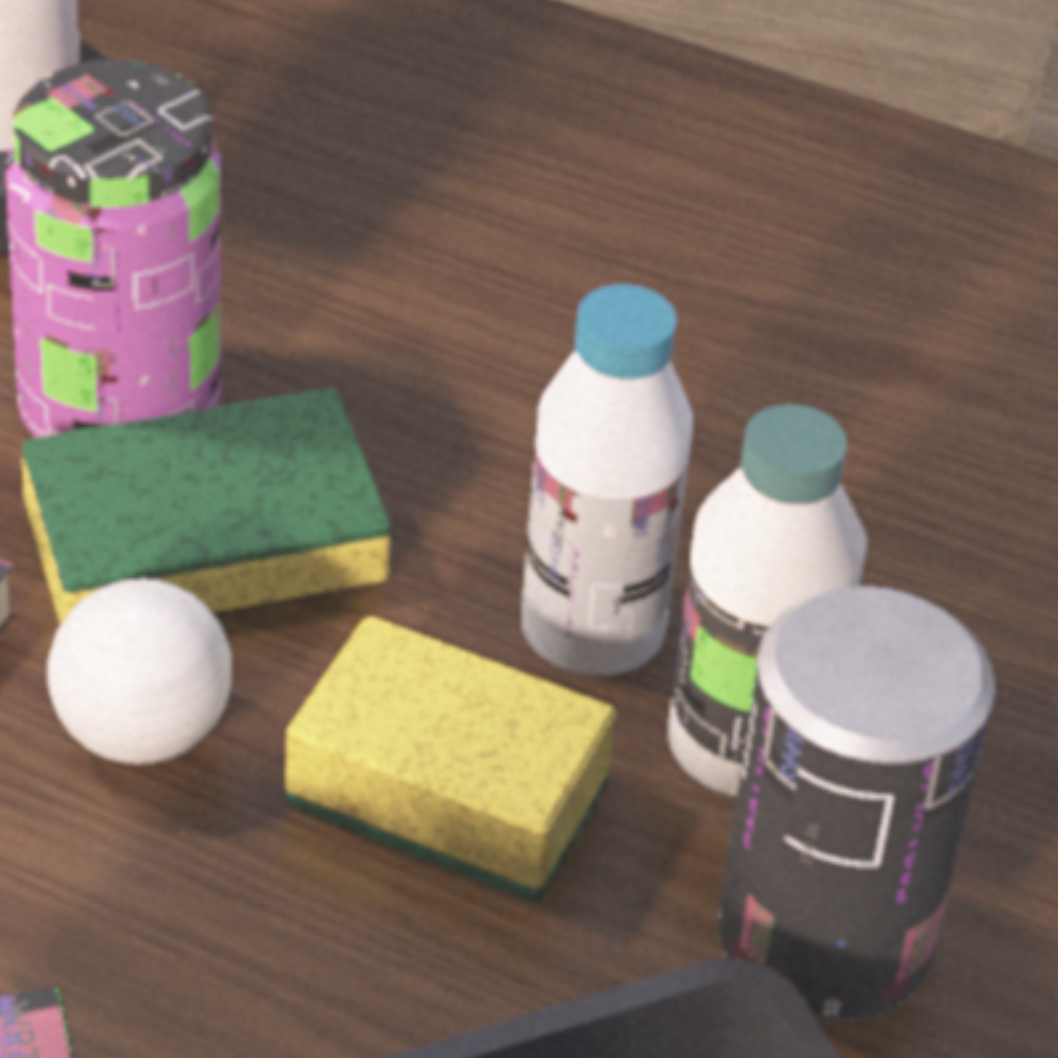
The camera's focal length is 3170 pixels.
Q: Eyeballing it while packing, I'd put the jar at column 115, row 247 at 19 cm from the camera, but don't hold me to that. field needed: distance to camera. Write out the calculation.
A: Physical size ≈ 12.3 cm
Opposite edges: (107, 59), (126, 419)
Size in the image = √((126 − 107)² + (419 − 59)²) = 361 px
Distance from the camera = focal length × physical size / size in the image = 3170 × 12.3 / 361 = 108.0 cm
